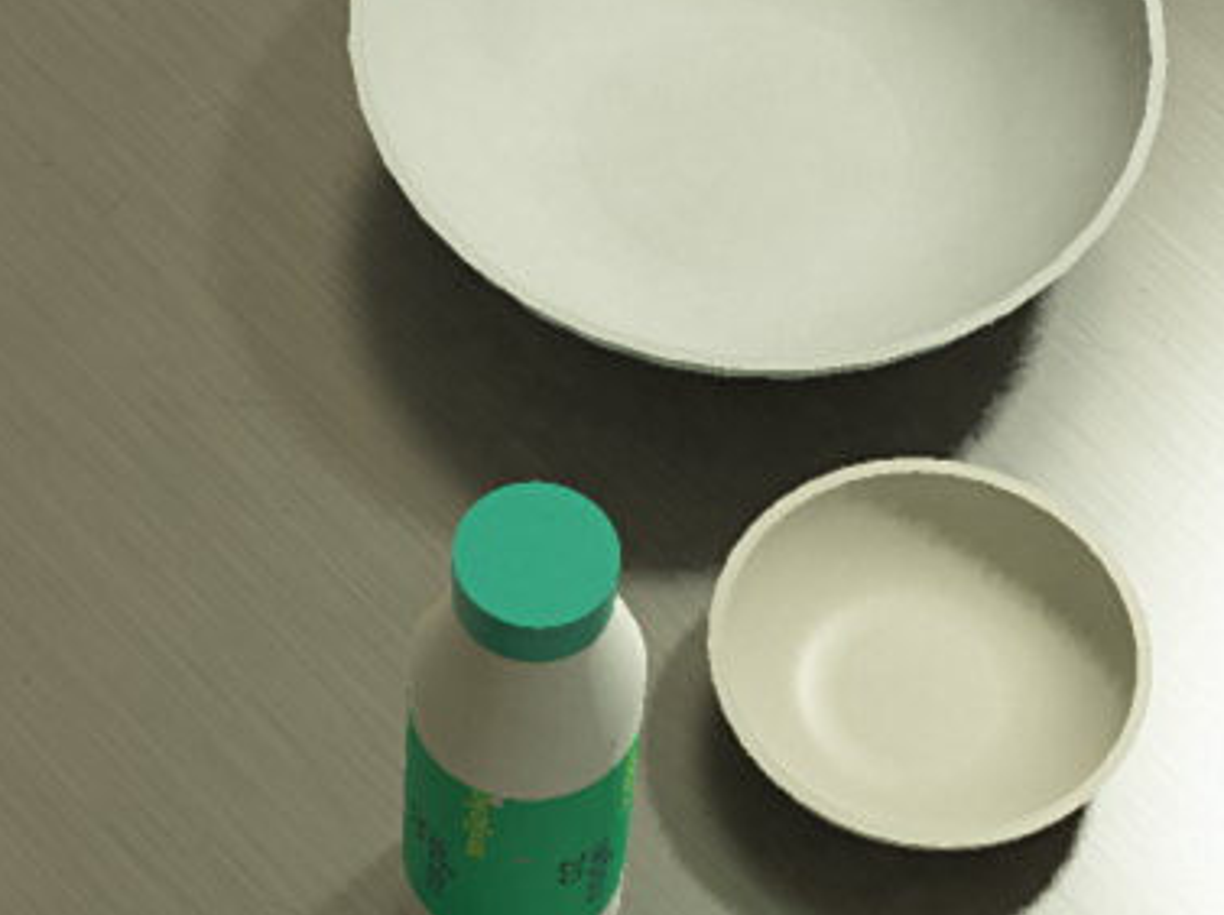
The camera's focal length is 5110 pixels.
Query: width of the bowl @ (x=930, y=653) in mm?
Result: Around 88mm across.
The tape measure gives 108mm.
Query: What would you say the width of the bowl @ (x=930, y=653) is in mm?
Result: You said it's 108mm.
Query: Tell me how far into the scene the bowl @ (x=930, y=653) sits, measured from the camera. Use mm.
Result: The depth is 1279mm.
